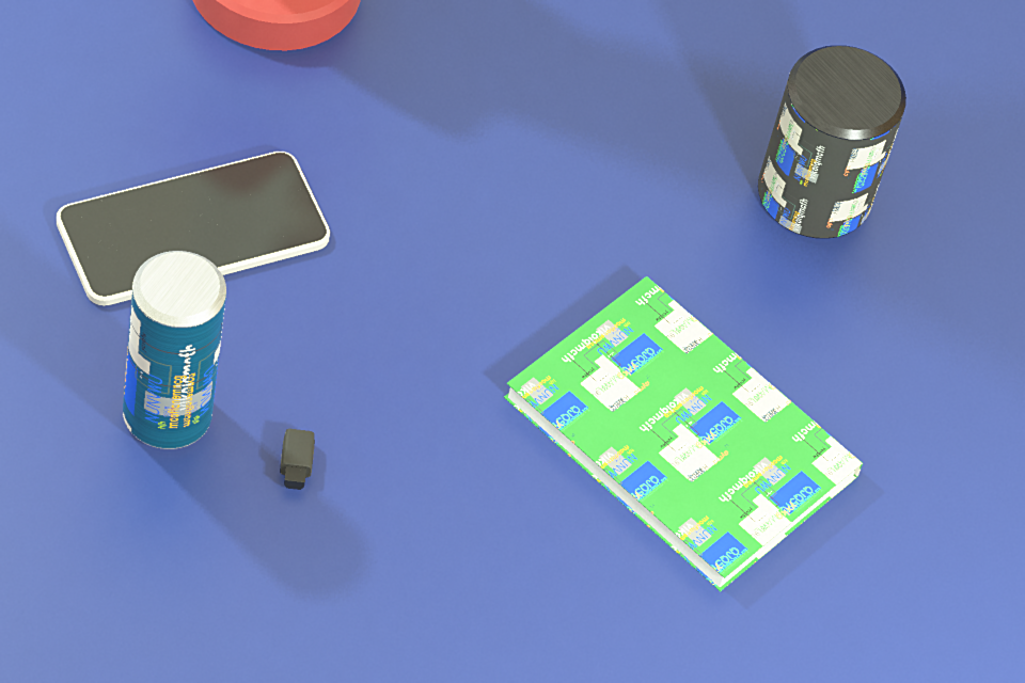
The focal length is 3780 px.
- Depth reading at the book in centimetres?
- It's about 227 cm away.
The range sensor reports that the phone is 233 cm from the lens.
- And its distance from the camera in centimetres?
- It's 233 cm away.
